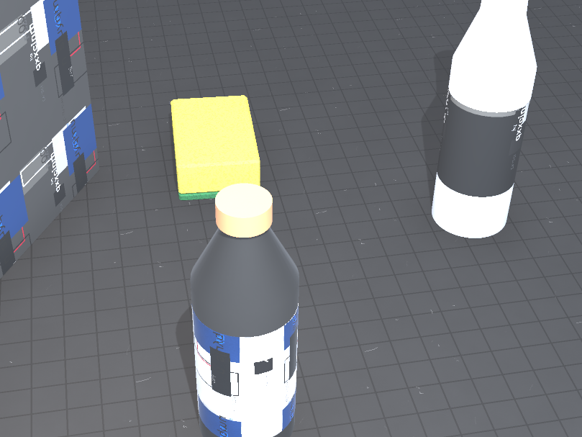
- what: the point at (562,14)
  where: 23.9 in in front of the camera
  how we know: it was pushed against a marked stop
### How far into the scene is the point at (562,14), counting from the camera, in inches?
23.9

